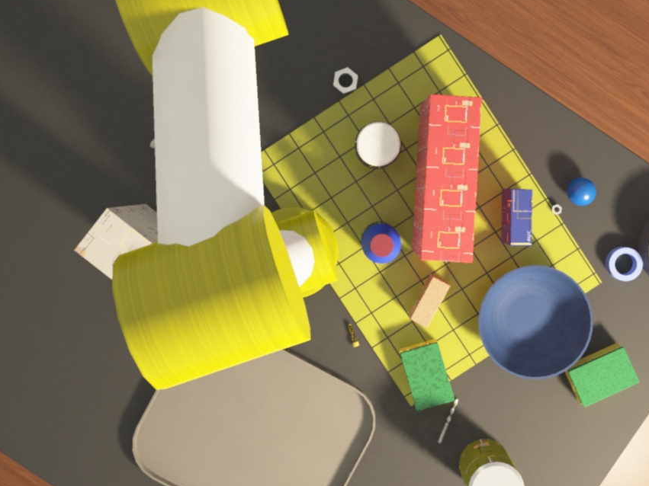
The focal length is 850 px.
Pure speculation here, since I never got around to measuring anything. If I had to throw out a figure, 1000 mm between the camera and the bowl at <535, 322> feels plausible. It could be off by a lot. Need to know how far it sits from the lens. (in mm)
1217

